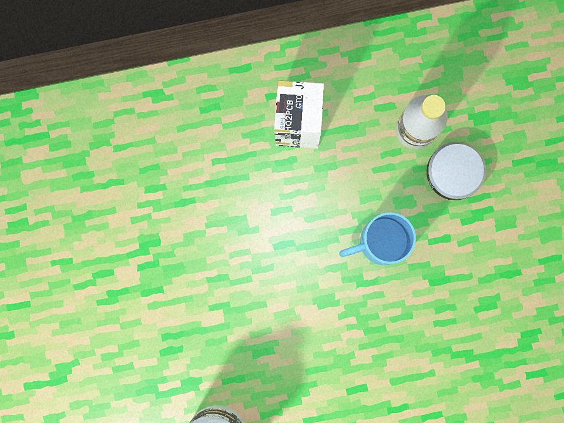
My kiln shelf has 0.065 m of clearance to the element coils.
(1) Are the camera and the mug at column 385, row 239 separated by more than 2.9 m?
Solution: no
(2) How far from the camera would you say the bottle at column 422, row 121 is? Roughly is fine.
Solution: 1.6 m
